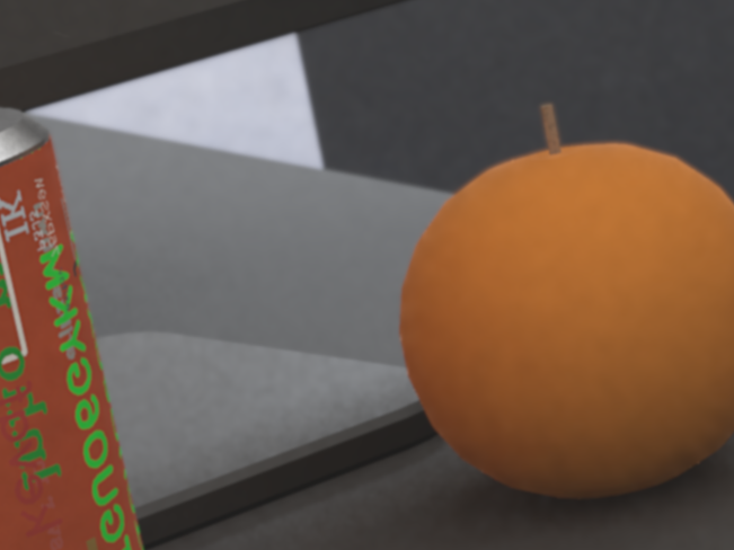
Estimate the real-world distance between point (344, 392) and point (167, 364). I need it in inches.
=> 3.2 in
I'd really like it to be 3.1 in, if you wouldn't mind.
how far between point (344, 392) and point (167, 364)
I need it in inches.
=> 3.2 in
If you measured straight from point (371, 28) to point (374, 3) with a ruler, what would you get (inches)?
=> 36.7 in
